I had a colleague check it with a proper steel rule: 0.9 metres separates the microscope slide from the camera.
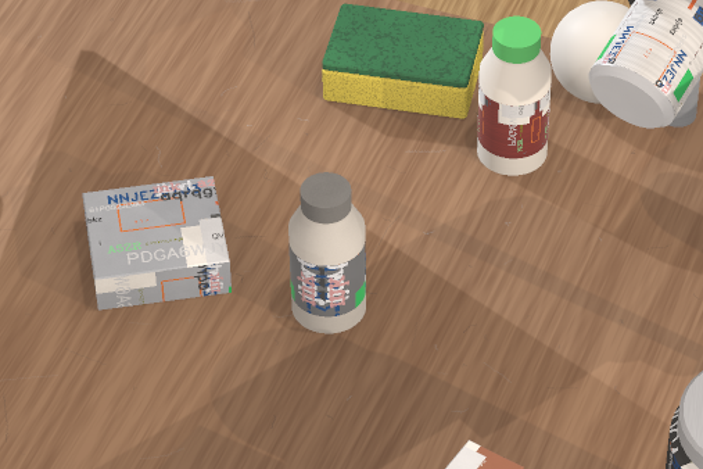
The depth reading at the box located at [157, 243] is 1.6 metres.
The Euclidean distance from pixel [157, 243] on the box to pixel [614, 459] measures 0.3 metres.
